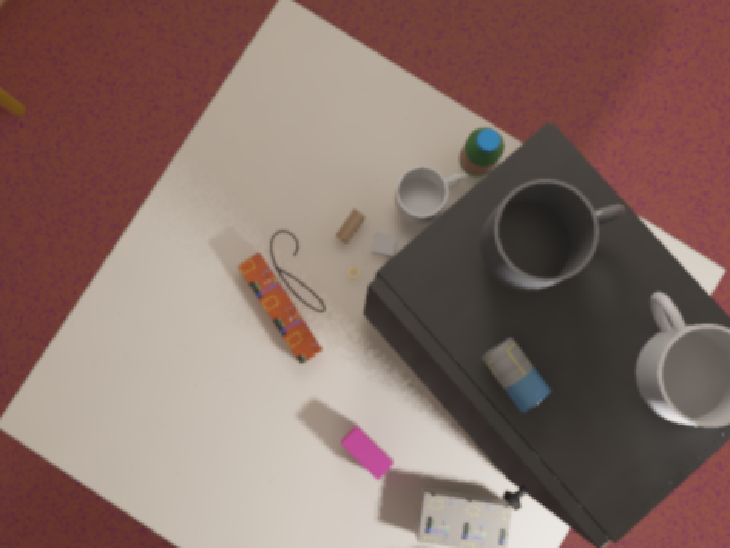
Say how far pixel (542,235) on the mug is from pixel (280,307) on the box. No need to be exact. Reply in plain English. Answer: It comes to 64 cm.
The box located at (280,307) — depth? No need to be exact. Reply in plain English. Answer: The box located at (280,307) sits about 160 cm away.
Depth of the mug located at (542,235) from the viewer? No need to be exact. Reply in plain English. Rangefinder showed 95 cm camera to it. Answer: I'll go with the given 95 cm.
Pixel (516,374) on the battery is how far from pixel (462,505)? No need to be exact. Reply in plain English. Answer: Straight line: 55 cm.
